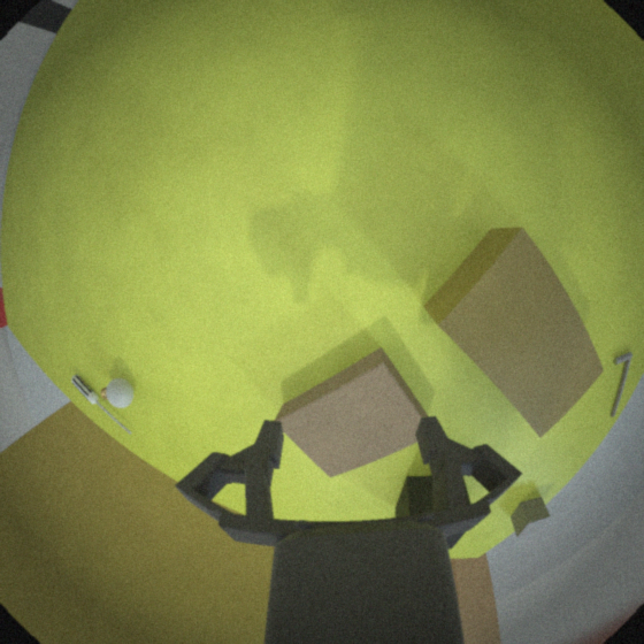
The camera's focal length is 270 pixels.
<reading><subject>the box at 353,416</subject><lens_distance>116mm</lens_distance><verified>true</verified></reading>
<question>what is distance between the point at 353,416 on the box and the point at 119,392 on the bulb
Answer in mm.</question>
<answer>163mm</answer>
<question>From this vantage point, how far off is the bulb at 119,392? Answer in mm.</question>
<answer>The camera is 146mm from the bulb at 119,392.</answer>
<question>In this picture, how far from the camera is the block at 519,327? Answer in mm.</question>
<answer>Depth: 81mm.</answer>
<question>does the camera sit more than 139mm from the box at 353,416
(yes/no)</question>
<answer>no</answer>
